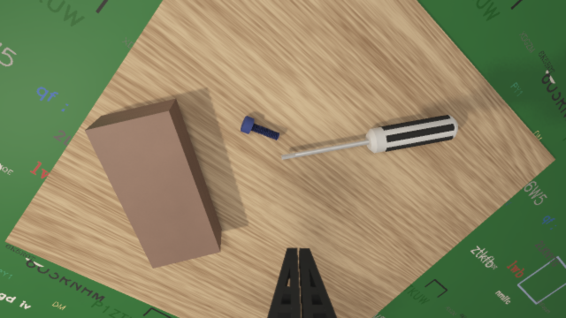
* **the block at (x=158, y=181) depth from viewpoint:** 0.218 m
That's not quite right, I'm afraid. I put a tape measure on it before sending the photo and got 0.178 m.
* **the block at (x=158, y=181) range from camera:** 0.178 m
